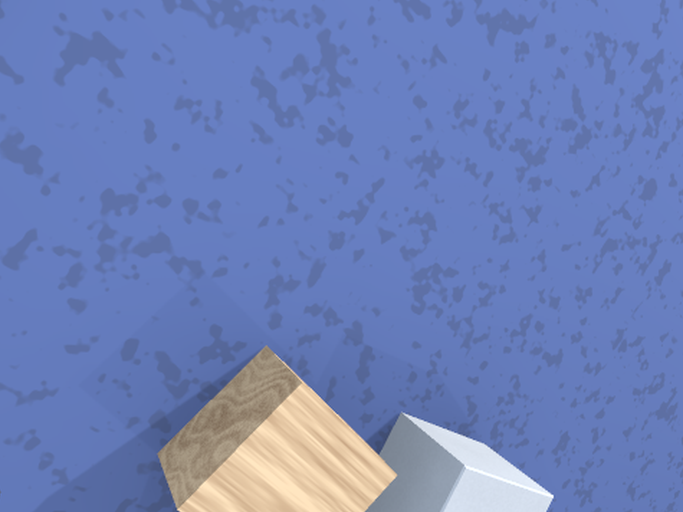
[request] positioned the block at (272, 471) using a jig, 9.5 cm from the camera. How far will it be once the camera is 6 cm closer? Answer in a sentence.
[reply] Going by the figure you gave, it's 3.5 cm.
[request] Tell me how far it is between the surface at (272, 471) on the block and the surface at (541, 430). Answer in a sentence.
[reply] I get 7.4 cm.
